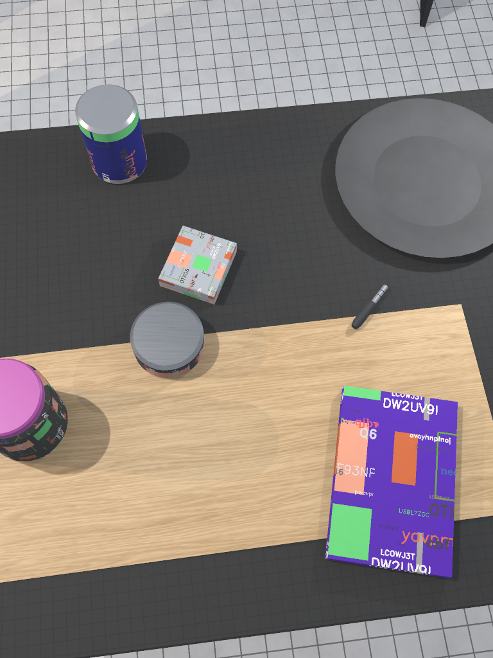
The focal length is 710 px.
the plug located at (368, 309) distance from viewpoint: 851 millimeters
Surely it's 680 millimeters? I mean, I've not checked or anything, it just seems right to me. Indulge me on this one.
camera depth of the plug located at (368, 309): 851 millimeters
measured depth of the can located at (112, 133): 832 millimeters
